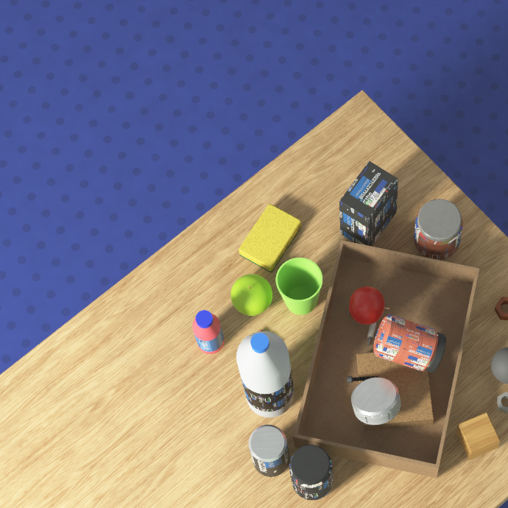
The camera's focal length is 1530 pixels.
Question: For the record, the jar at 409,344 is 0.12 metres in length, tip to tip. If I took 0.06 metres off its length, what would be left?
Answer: Going by the figure you gave, it's 0.06 metres.

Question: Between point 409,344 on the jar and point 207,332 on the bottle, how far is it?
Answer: It comes to 0.36 metres.

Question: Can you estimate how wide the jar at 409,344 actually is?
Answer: 0.08 metres

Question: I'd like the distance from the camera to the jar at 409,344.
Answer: 2.66 metres from the camera.

